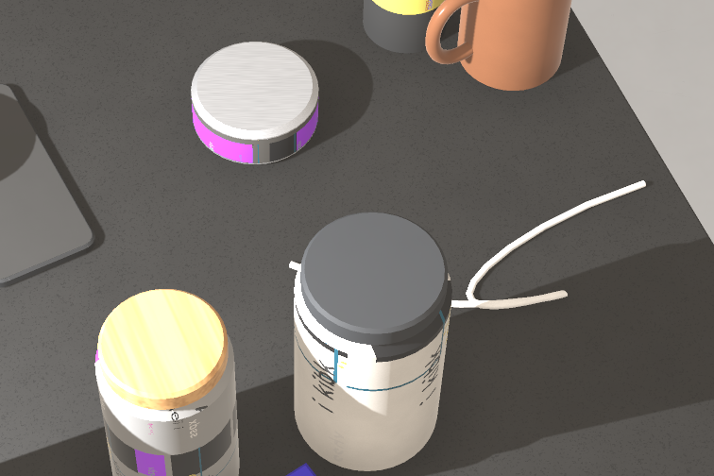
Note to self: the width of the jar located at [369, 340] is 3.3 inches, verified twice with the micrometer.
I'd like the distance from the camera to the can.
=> Approximately 47.3 inches
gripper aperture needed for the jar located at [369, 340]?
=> 3.3 inches
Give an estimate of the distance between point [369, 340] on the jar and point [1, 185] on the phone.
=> Approximately 13.3 inches
